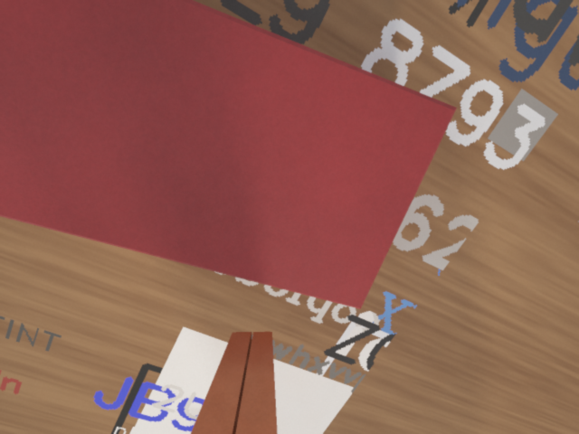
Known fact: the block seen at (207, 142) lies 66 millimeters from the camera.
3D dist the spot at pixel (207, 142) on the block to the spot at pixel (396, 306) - 107 millimeters
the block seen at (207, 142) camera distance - 66 millimeters
